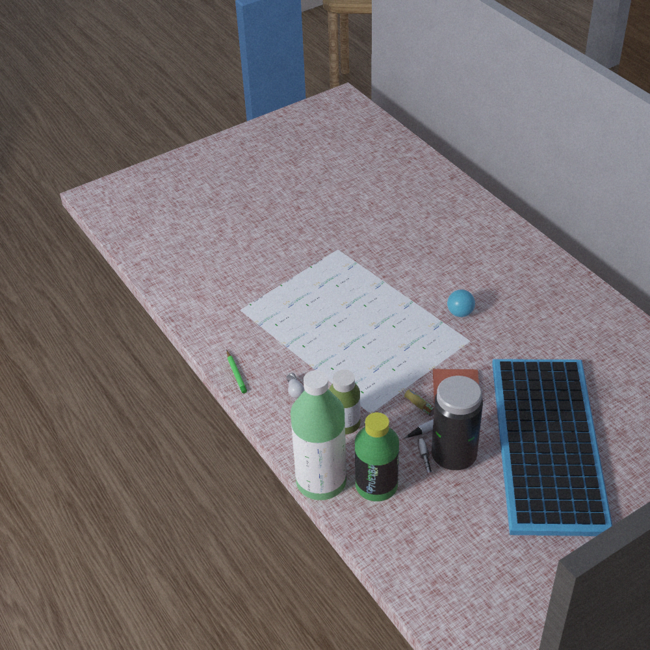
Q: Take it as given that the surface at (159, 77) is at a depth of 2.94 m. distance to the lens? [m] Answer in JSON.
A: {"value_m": 2.94}
